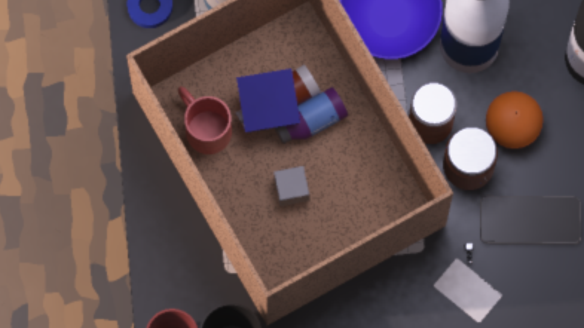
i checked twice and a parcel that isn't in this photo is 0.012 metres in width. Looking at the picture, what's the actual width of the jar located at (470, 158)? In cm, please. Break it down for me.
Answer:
Distance from the camera ≈ 494.4 cm
Endpoints: (445, 158), (497, 158)
Span in the image = 497 - 445 = 52 px
Focal length ≈ 3440 px
Physical span = distance from the camera * span in the image / focal length = 494.4 * 52 / 3440 = 7.5 cm
